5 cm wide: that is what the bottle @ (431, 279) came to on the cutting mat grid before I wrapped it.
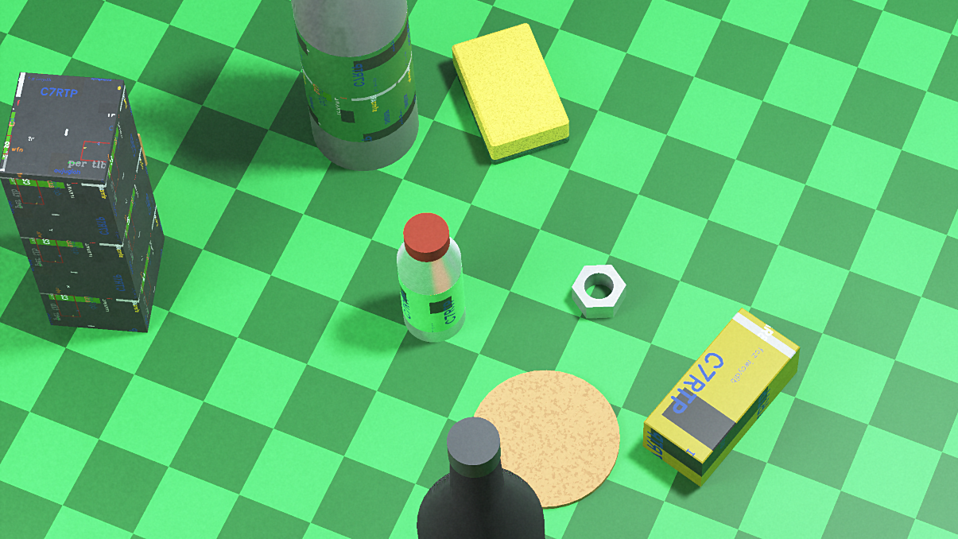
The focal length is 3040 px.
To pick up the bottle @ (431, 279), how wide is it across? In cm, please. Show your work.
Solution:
Actual size = 5.0 cm, as given
So the width is 5.0 cm.
